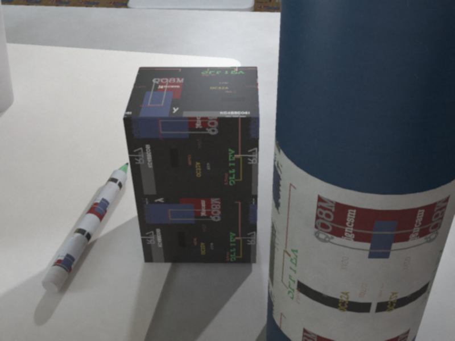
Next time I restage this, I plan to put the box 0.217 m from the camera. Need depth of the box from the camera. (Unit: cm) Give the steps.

Real size ≈ 8.0 cm
Edge pixels: (129, 164), (258, 164)
Size in pixels = 258 - 129 = 129 px
Focal length ≈ 560 px
Depth = focal length * real size / size in pixels = 560 * 8.0 / 129 = 34.7 cm
